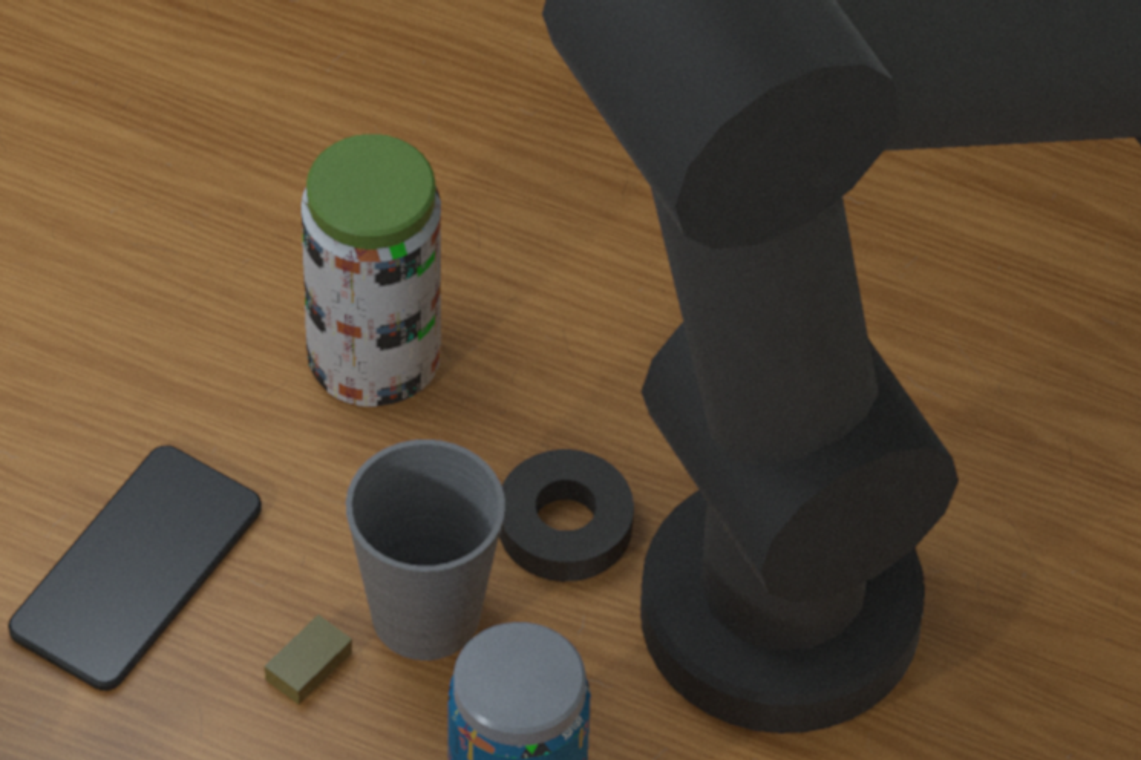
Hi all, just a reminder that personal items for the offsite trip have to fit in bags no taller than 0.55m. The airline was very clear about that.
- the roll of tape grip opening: 0.07m
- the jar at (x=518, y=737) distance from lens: 2.45m
